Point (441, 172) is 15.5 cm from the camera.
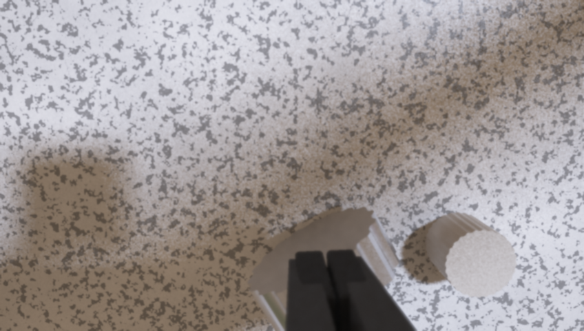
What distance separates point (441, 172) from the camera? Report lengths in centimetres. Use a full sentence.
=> Point (441, 172) has a depth from the camera of 15.5 cm.
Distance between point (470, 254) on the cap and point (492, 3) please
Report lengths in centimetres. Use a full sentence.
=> Taking depth into account, point (470, 254) on the cap and point (492, 3) are 8.8 cm apart.
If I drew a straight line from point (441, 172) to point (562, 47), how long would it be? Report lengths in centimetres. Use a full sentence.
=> Going straight from point (441, 172) to point (562, 47) covers 6.2 cm.
